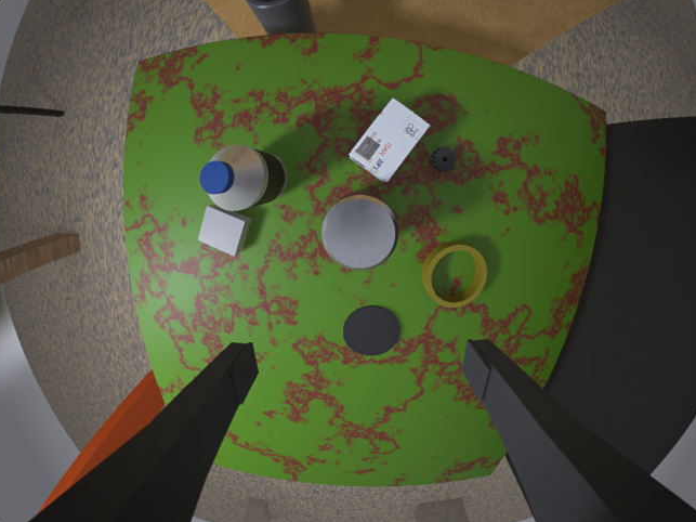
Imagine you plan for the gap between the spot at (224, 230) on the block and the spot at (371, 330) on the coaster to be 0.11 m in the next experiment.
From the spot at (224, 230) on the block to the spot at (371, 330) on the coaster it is 0.26 m.
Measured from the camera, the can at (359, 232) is 0.26 m away.
